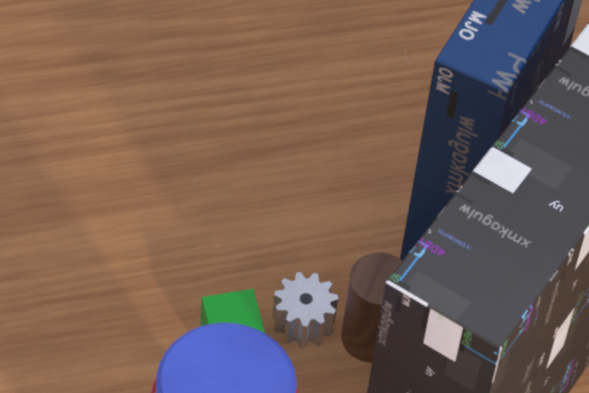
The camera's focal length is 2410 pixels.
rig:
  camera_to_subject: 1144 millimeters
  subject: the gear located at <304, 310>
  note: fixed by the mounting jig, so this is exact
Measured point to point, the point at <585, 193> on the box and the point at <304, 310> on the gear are 207 millimeters apart.
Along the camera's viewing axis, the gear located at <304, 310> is 1144 millimeters out.
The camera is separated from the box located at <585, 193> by 980 millimeters.
